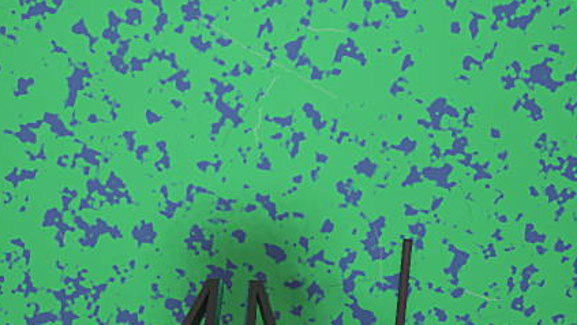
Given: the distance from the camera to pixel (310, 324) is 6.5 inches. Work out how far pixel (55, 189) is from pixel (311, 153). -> around 3.6 inches
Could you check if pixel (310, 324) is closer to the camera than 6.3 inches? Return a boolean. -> false
